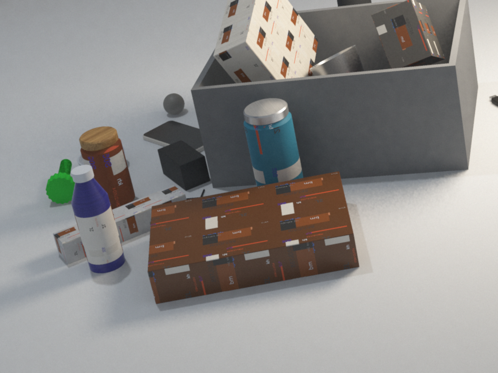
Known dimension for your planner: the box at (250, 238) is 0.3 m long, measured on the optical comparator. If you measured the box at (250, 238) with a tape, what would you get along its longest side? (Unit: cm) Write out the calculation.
True size = 30.0 cm (your figure)
So the length is 30.0 cm.
